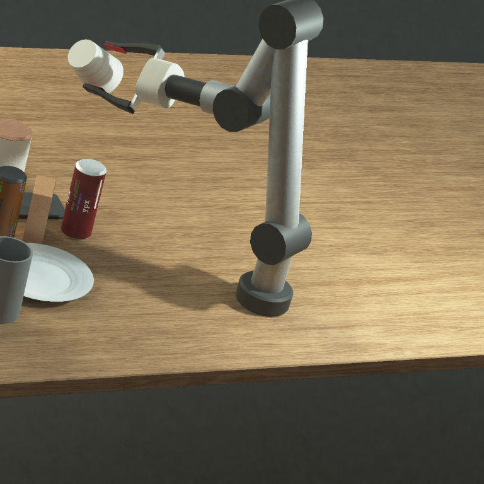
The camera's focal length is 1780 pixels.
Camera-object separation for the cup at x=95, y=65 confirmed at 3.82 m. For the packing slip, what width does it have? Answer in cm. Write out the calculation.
Distance from the camera = 382.0 cm (given)
Edge pixels: (82, 83), (105, 51)
Size in pixels = √((105 - 82)² + (83 - 51)²) = 39 px
True size = distance from the camera · size in pixels / focal length = 382.0 · 39 / 1780 = 8.4 cm
